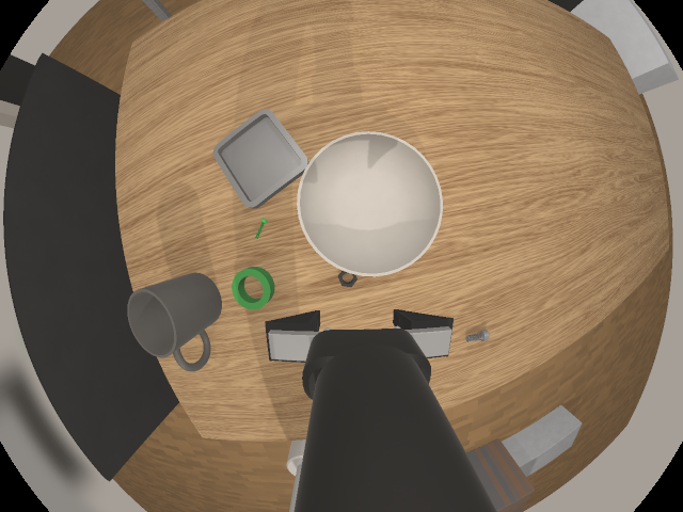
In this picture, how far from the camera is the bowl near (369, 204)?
26.9 cm
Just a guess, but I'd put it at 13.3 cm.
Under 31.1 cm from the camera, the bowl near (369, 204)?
yes
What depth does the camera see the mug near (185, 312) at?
20.4 cm
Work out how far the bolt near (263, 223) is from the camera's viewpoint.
27 cm
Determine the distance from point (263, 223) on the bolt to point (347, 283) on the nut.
12 cm
